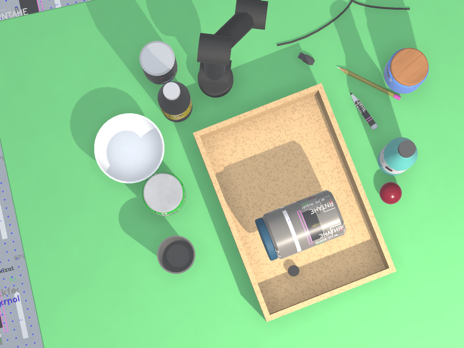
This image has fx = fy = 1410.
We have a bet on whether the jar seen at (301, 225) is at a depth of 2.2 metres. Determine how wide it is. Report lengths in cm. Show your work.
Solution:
Distance from the camera ≈ 260.1 cm
Endpoints: (292, 203), (309, 248)
Apparent size = √((309 - 292)² + (248 - 203)²) = 48 px
Physical size = distance from the camera · apparent size / focal length = 260.1 · 48 / 1410 = 8.9 cm
